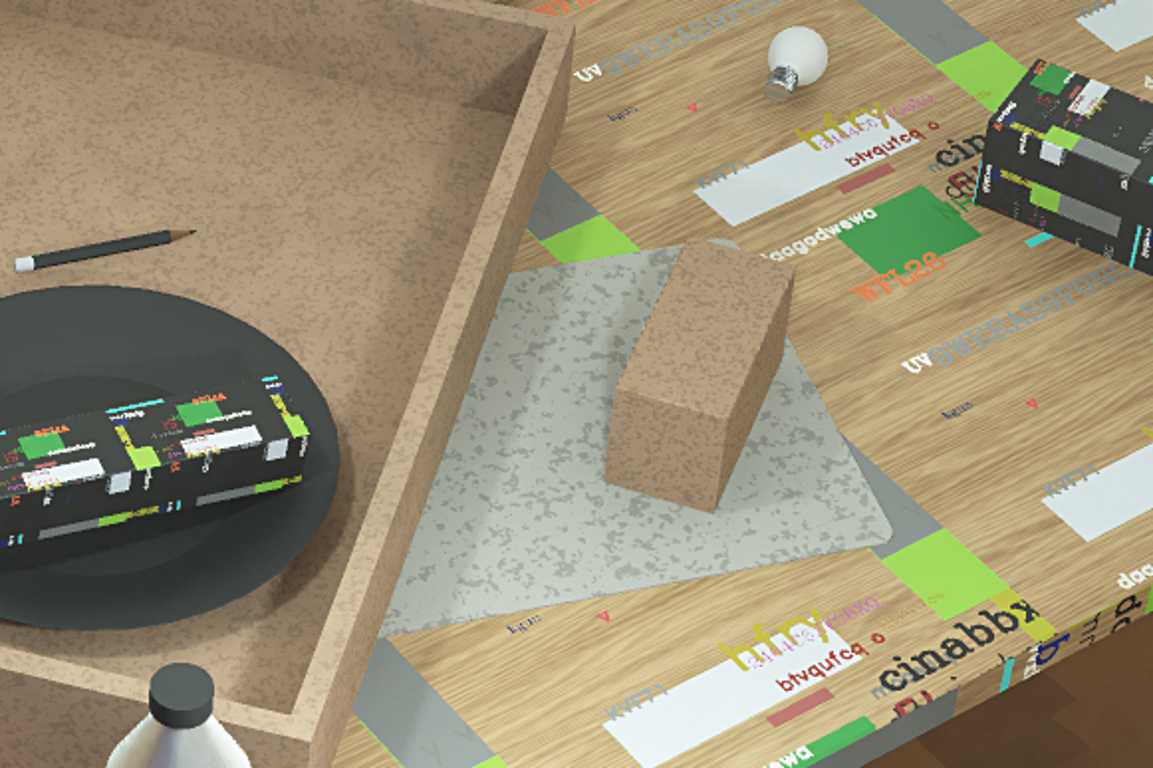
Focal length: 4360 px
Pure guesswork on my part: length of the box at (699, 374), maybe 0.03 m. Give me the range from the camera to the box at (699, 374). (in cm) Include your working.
Actual size: about 15.0 cm
Opposite edges: (646, 493), (750, 255)
Size in pixels = sqrt((750 - 646)^2 + (493 - 255)^2) = 260 px
Depth = focal length * actual size / size in pixels = 4360 * 15.0 / 260 = 251.5 cm
